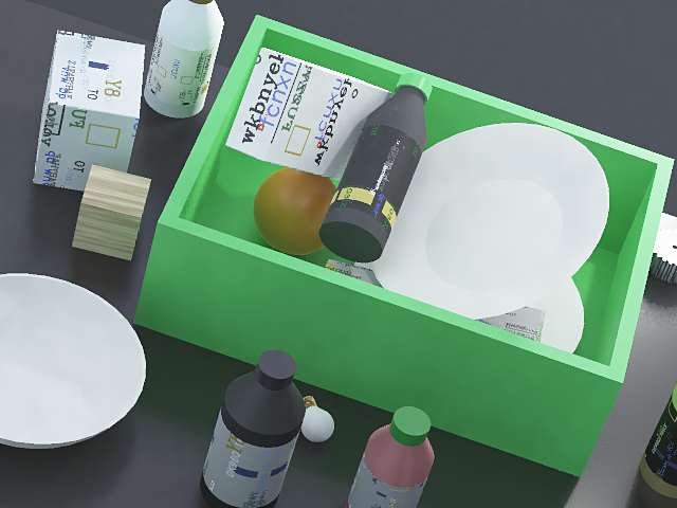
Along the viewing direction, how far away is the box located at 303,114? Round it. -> 200cm
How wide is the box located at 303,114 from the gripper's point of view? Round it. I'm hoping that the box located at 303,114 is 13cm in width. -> 9cm
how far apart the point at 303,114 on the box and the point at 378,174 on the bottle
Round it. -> 8cm
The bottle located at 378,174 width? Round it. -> 5cm
